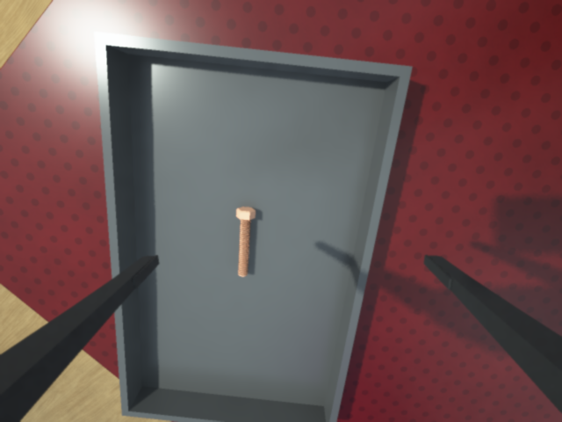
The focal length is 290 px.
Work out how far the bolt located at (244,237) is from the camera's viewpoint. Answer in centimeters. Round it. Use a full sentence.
Along the camera's viewing axis, the bolt located at (244,237) is 23 centimetres out.
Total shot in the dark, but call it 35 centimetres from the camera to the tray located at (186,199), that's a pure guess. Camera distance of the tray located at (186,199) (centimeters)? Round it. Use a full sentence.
The tray located at (186,199) has a depth from the camera of 23 centimetres.
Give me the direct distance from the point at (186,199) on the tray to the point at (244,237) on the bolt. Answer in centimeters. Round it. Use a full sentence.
In the real scene, the point at (186,199) on the tray and the point at (244,237) on the bolt are separated by 5 centimetres, point to point.
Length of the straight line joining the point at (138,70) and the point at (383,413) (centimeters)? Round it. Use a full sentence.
The Euclidean distance from the point at (138,70) to the point at (383,413) measures 37 centimetres.
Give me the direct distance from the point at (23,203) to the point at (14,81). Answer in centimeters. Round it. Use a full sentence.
The distance from the point at (23,203) to the point at (14,81) is 9 centimetres.
